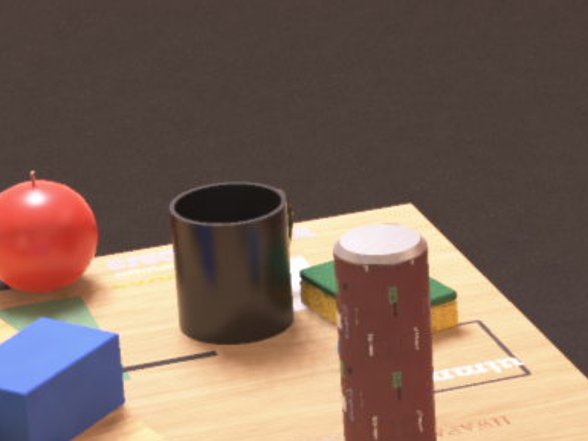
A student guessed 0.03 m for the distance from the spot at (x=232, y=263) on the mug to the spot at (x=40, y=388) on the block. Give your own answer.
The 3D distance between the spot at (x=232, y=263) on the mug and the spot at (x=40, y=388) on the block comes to 0.18 m.
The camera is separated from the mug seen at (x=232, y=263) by 1.7 m.
